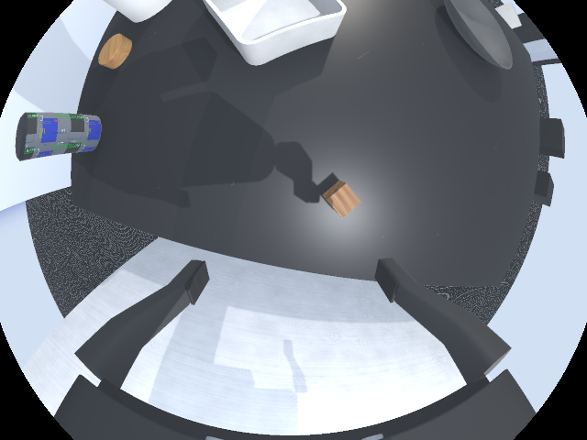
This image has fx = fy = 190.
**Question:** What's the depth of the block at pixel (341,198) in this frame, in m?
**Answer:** 0.177 metres.

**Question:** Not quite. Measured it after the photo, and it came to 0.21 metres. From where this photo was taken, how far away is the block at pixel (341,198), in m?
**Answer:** 0.21 metres.

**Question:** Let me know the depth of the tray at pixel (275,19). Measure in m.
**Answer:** 0.156 metres.

